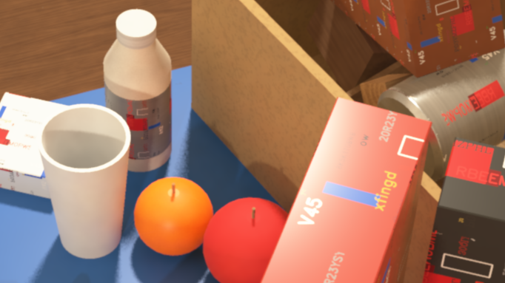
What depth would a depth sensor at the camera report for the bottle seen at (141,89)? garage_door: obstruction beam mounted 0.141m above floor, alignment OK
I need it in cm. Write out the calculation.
True size ≈ 5.1 cm
Edges: (104, 90), (171, 90)
Apparent size = 171 - 104 = 67 px
Focal length ≈ 1590 px
Distance = focal length · true size / apparent size = 1590 · 5.1 / 67 = 121.0 cm
